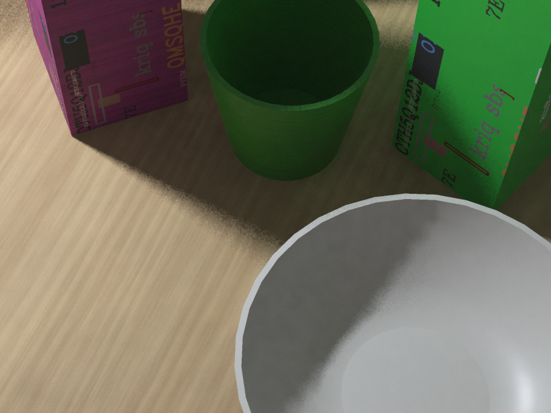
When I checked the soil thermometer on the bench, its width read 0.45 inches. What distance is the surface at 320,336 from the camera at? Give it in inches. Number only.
21.9
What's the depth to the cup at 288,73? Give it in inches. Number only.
24.8
